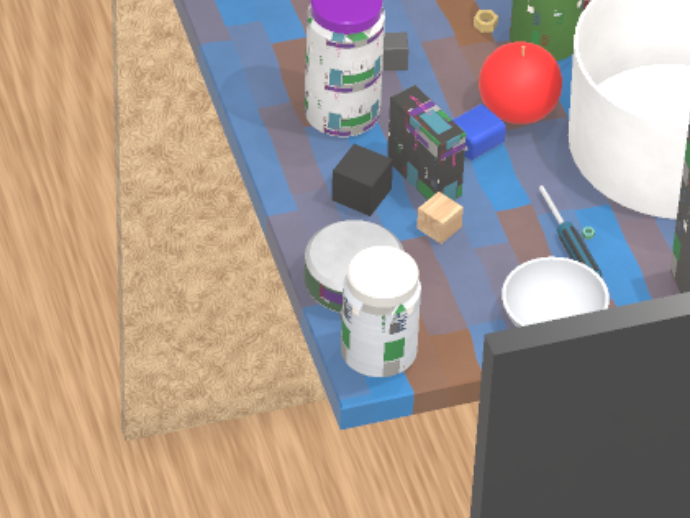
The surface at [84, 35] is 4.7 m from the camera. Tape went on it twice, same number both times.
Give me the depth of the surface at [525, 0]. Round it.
It's 3.4 m away.

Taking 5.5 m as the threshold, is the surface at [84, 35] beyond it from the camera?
No

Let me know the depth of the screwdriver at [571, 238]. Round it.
Depth: 3.3 m.

